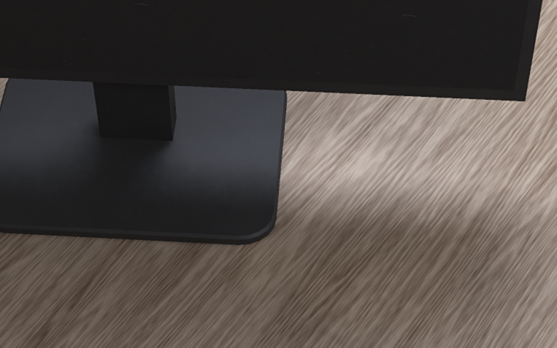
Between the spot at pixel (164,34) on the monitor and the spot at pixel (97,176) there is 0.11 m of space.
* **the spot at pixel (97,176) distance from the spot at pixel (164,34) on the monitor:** 0.11 m
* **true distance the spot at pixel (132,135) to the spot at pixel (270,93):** 0.094 m
